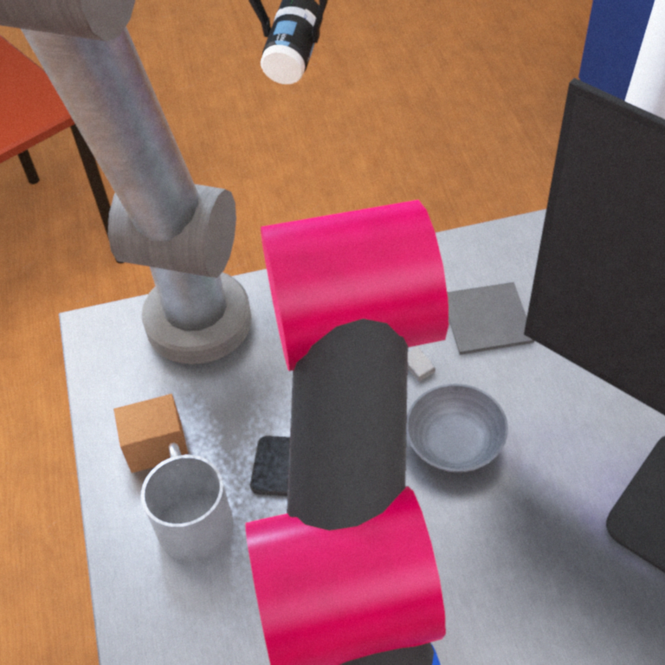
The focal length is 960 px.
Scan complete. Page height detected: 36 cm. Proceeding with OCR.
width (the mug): 8.8 cm
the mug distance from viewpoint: 110 cm
